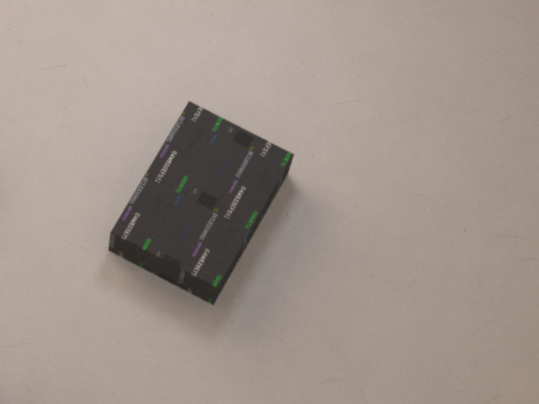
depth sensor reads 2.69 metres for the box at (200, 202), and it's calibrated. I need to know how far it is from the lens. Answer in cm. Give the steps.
Depth ≈ 269.0 cm, as given
No estimate is needed, so the answer is 269.0 cm.
